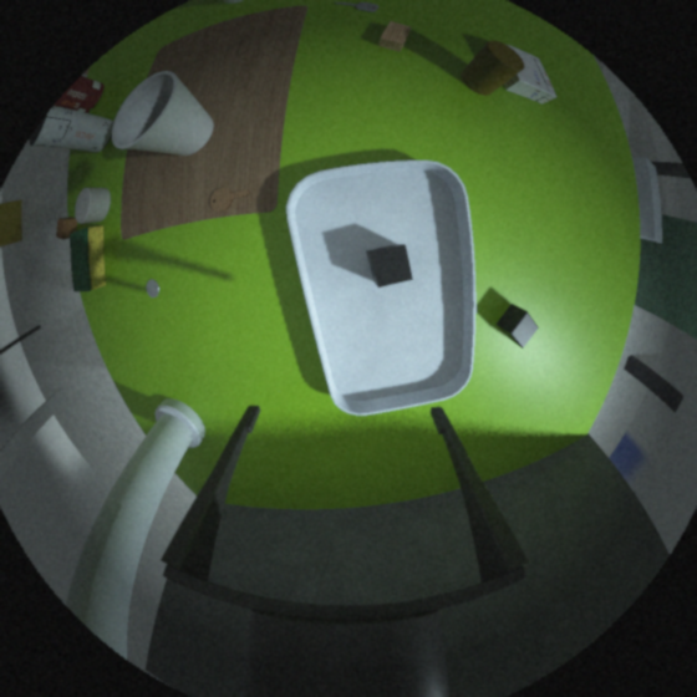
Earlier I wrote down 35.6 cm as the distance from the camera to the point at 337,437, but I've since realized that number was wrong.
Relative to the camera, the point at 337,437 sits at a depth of 31.7 cm.
